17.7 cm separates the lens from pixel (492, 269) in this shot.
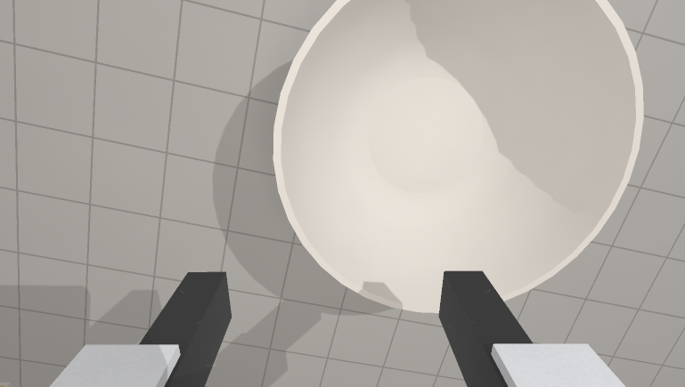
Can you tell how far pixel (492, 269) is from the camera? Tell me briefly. Depth: 17.7 cm.
